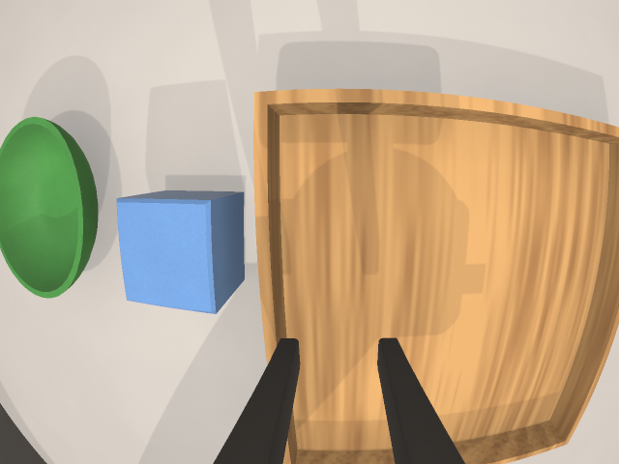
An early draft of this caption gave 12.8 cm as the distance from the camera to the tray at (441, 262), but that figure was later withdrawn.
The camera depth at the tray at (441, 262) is 11.4 cm.
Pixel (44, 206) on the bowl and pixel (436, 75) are 19.6 cm apart.
